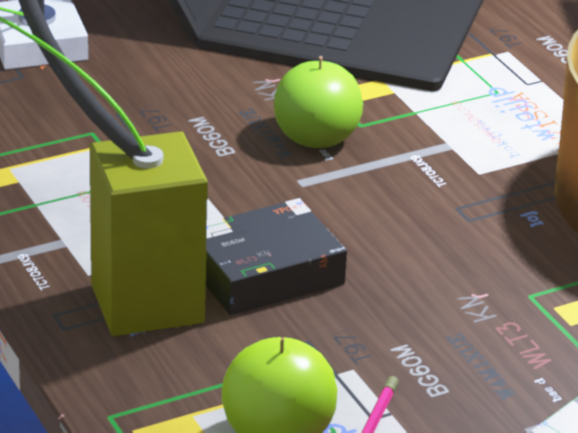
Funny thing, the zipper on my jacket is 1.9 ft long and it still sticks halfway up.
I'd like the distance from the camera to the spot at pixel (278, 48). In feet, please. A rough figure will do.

Approximately 6 ft

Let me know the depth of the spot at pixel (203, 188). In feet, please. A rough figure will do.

Approximately 5 ft

